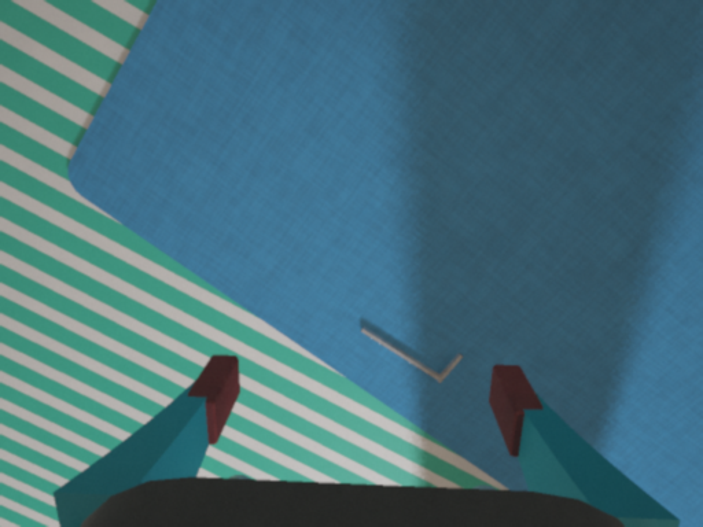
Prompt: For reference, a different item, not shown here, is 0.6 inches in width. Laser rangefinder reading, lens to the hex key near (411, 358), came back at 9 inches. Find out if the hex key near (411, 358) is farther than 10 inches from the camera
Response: nope

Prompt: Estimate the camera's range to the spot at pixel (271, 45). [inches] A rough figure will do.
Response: 8

